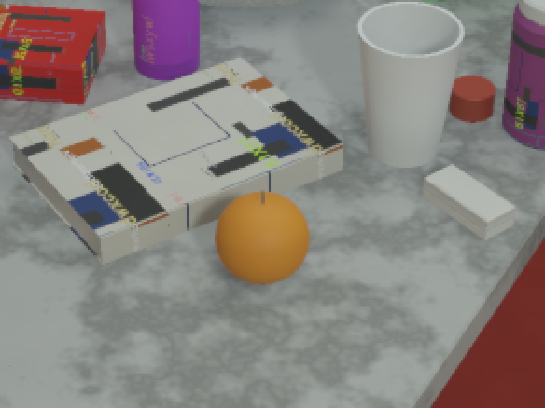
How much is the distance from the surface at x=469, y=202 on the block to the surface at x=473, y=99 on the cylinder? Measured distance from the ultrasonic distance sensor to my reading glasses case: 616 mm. 128 mm
